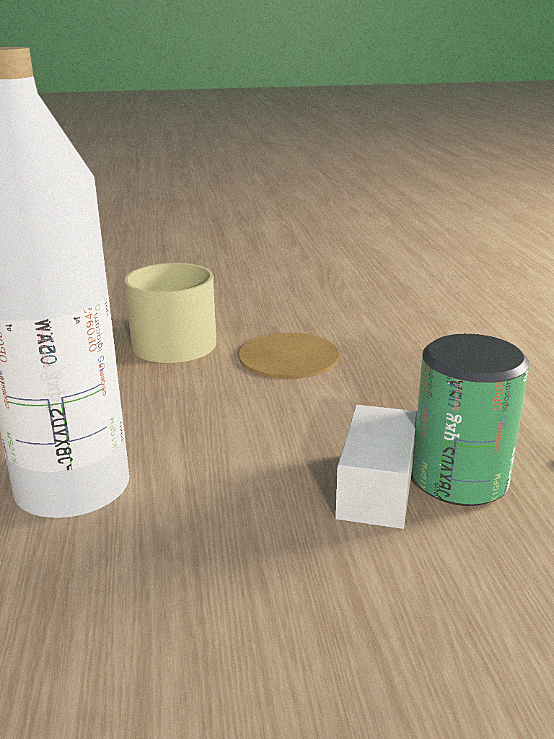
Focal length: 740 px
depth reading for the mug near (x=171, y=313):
74.1 cm
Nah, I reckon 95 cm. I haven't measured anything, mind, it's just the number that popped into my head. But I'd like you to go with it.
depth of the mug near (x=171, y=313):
74.1 cm
